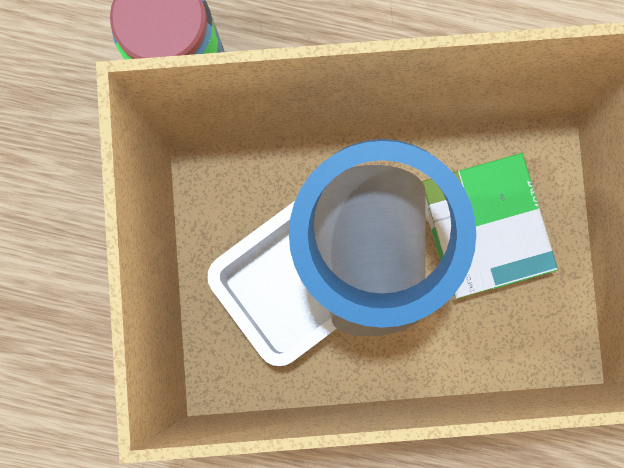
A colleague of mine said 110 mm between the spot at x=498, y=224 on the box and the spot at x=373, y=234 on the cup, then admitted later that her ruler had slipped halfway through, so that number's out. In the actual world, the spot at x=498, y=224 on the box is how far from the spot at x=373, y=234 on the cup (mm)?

142mm

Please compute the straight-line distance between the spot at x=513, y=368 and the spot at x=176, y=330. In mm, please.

233mm

